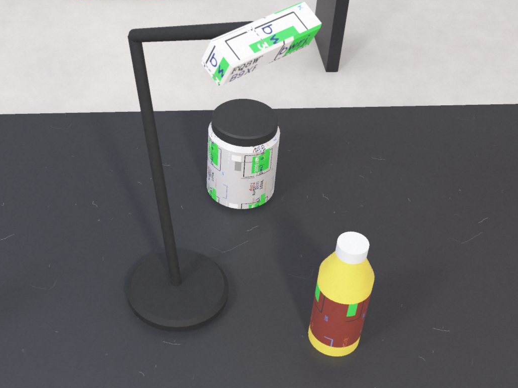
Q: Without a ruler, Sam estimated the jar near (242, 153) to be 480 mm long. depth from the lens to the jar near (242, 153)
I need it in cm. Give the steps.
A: Physical size ≈ 13.3 cm
Edges: (241, 208), (244, 99)
Apparent size = √((244 − 241)² + (208 − 99)²) = 109 px
Focal length ≈ 770 px
Distance = focal length × physical size / apparent size = 770 × 13.3 / 109 = 94.0 cm
